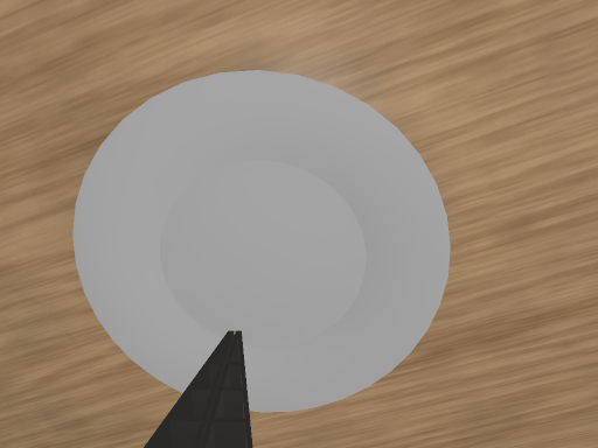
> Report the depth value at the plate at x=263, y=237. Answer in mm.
That's 263 mm.
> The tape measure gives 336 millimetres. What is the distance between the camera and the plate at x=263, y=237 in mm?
Depth: 336 mm.
